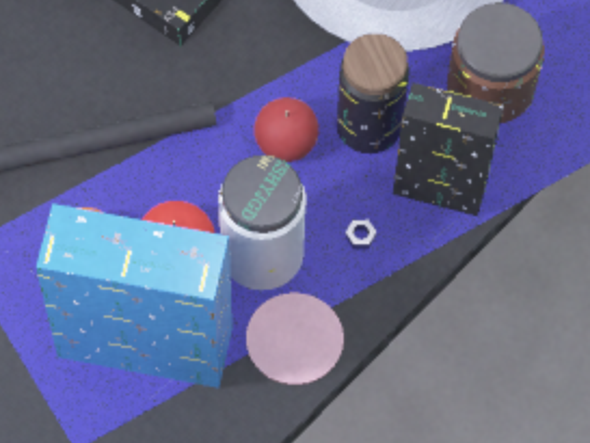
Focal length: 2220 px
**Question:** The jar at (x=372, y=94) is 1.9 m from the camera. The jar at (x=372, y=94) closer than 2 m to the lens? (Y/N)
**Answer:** Y

